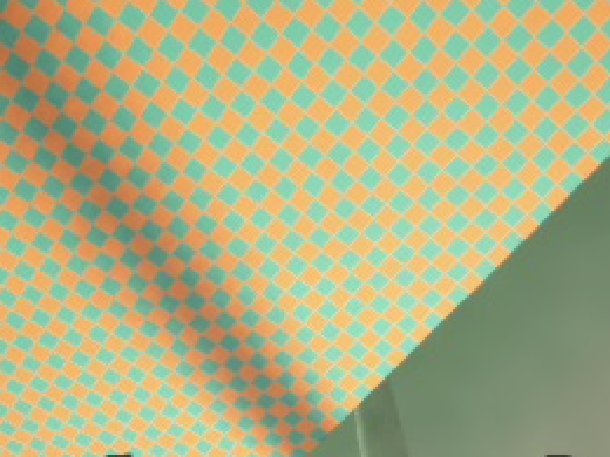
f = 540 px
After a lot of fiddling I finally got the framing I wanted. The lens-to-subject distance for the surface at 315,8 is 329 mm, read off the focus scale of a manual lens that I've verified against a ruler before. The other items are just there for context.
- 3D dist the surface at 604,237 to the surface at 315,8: 321 mm
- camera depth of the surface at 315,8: 329 mm
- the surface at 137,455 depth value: 447 mm
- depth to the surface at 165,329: 405 mm
